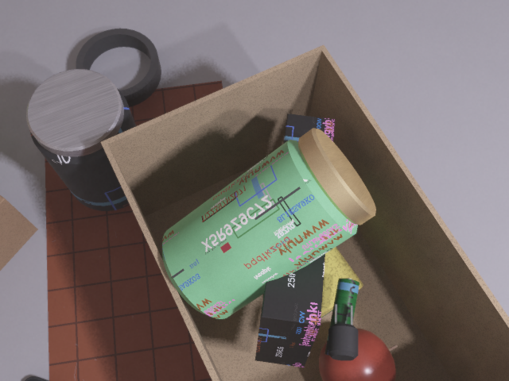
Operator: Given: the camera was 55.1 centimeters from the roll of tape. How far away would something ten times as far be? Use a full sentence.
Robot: Going by the figure you gave, it's 551 centimeters.
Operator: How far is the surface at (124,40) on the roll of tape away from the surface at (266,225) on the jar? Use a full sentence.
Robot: The distance from the surface at (124,40) on the roll of tape to the surface at (266,225) on the jar is 32.1 centimeters.
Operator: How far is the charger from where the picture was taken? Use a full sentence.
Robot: Measured from the camera, the charger is 36.9 centimeters away.
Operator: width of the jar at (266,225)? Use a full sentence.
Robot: The span of the jar at (266,225) from edge to edge is 6.1 centimeters.
